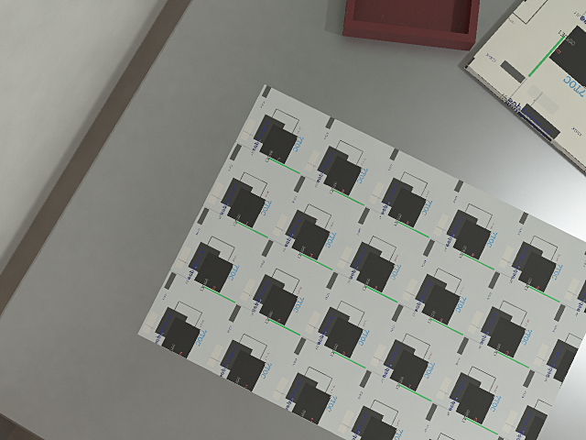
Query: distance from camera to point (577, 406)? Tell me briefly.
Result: I'd say 599 millimeters.
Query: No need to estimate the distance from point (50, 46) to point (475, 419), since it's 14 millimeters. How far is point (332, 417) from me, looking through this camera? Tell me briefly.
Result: Estimated at 597 millimeters.
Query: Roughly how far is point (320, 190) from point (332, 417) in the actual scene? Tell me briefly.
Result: It comes to 168 millimeters.
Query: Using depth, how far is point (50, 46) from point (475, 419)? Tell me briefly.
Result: It looks closer to 392 millimeters, so I'd double-check that 14 millimeters.
